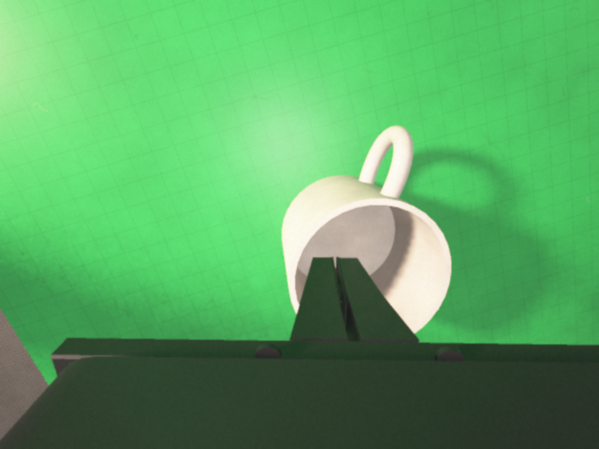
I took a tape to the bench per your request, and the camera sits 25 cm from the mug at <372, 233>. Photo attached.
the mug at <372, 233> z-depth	25 cm.
